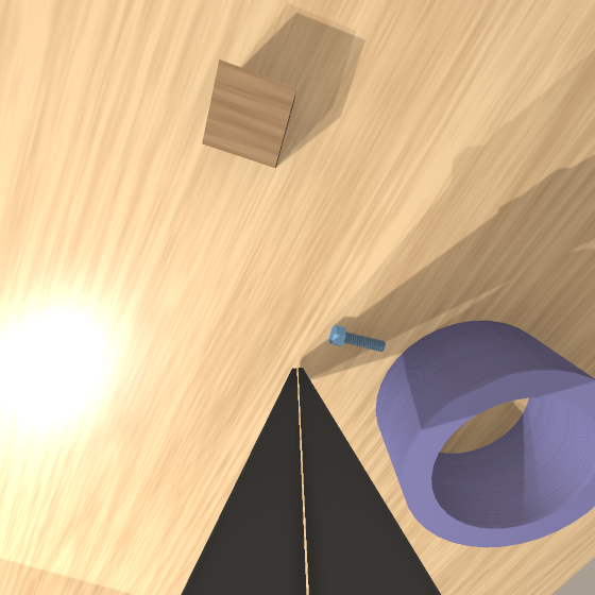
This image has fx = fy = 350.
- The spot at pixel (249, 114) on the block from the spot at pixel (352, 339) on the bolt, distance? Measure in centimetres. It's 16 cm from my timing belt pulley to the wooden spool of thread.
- Approx. 11.1 cm.
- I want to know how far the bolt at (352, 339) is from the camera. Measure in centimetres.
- Approx. 17.8 cm.
